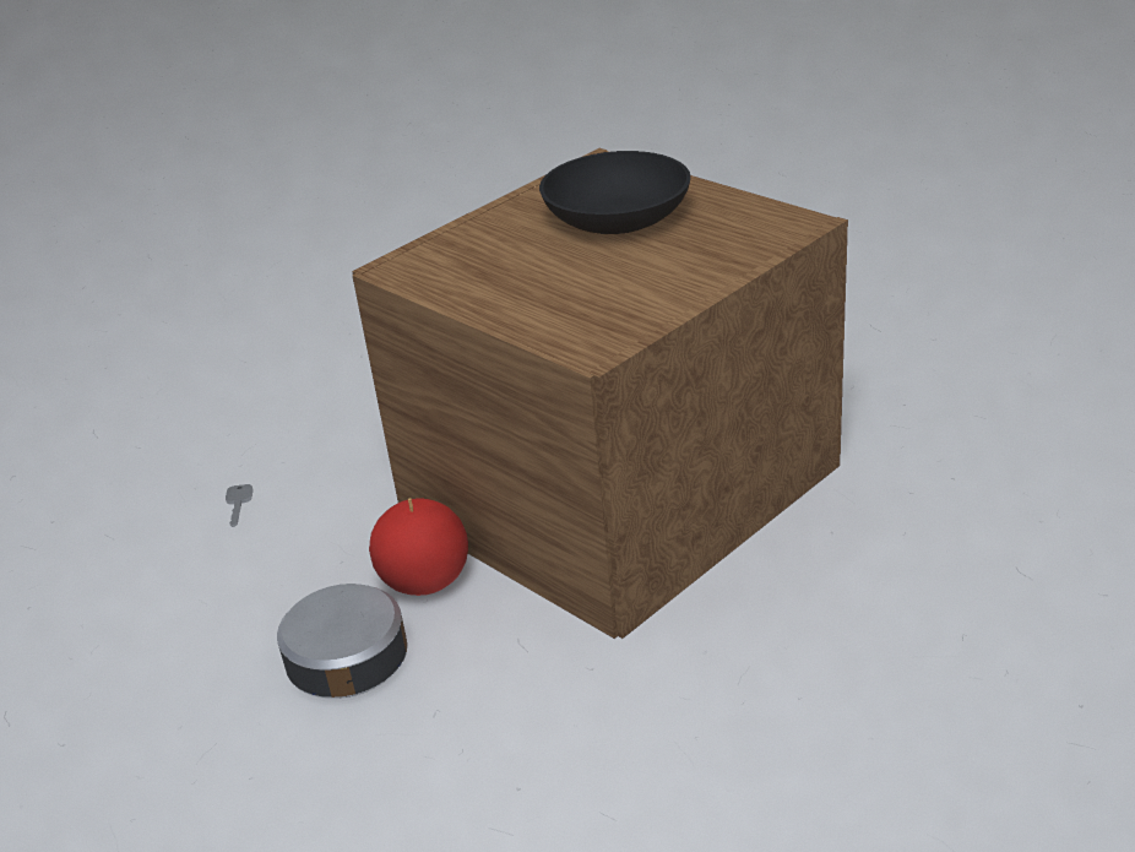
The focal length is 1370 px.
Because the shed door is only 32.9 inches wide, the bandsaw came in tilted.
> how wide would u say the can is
3.2 inches
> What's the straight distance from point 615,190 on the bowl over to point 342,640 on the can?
15.2 inches
